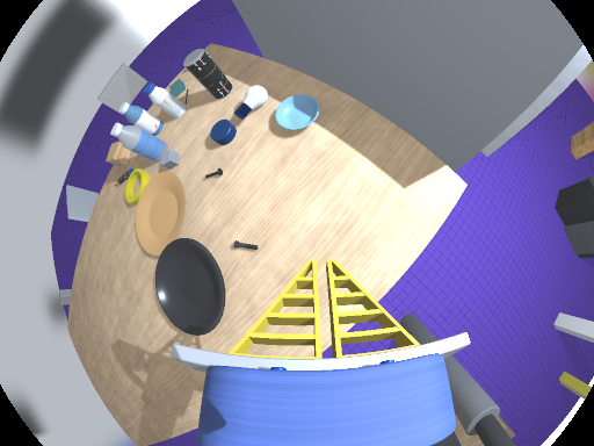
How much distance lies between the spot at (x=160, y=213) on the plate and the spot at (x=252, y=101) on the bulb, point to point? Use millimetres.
about 315 mm
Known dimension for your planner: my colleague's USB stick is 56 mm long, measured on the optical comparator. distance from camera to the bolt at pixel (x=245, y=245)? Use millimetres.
about 342 mm
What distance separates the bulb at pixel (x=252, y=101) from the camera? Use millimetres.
about 352 mm
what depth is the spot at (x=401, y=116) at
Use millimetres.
about 482 mm
